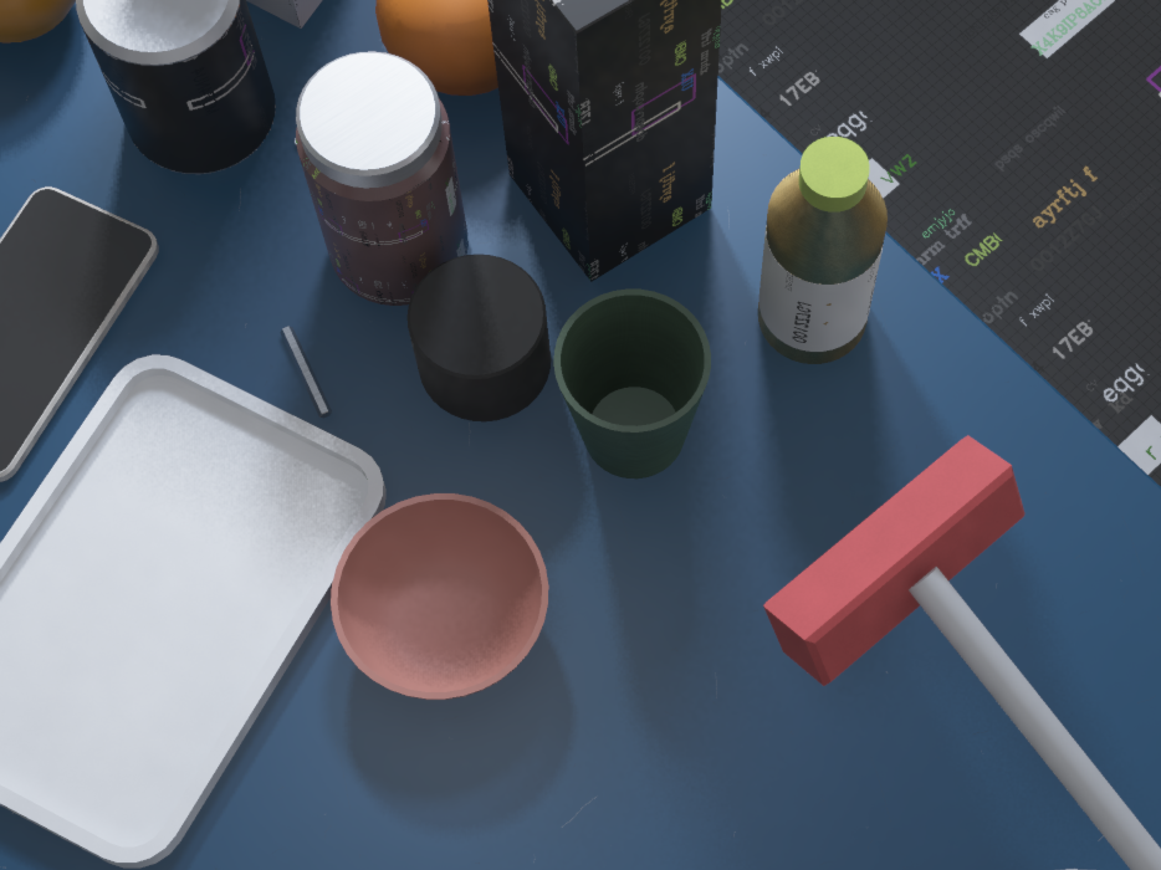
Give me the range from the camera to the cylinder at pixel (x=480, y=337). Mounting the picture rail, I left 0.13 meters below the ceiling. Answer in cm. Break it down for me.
Physical size ≈ 6.2 cm
Opposite edges: (412, 345), (547, 330)
Apparent size = √((547 − 412)² + (345 − 330)²) = 136 px
Focal length ≈ 2220 px
Depth = focal length × physical size / apparent size = 2220 × 6.2 / 136 = 101.2 cm
